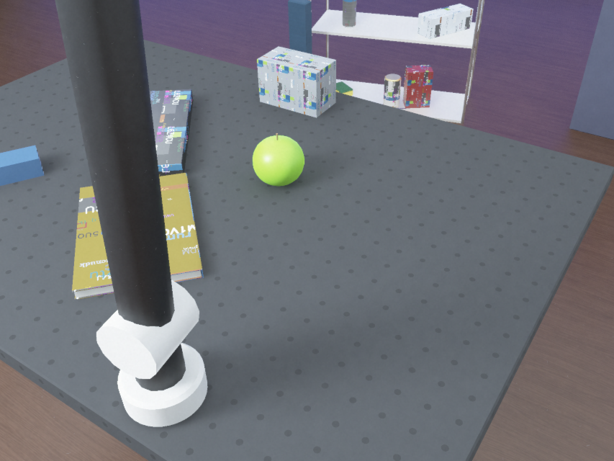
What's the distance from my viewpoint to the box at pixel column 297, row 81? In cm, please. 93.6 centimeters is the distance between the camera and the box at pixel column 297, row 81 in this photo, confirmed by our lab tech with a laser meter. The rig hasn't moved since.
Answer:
93.6
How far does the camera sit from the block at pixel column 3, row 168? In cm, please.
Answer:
81.4
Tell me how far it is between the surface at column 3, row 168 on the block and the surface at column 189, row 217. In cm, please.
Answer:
27.3
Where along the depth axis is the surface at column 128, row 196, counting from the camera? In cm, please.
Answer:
39.4
